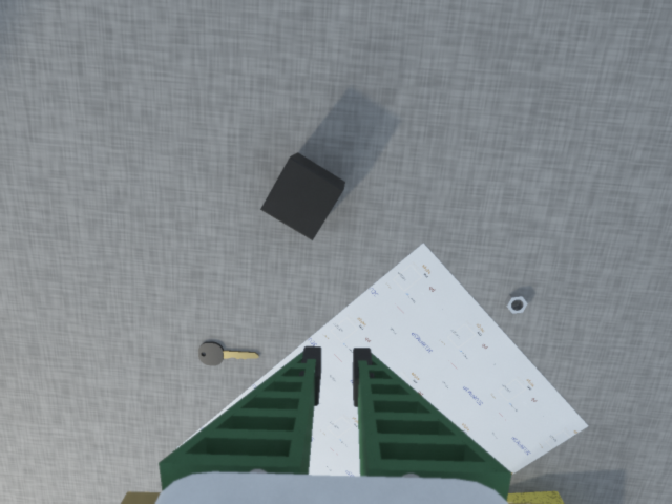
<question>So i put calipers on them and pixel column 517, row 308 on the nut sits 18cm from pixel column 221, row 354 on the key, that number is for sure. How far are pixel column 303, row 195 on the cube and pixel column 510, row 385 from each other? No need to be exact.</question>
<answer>I get 18cm.</answer>
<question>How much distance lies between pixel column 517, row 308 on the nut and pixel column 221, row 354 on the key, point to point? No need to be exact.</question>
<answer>Using the given value, 18cm.</answer>
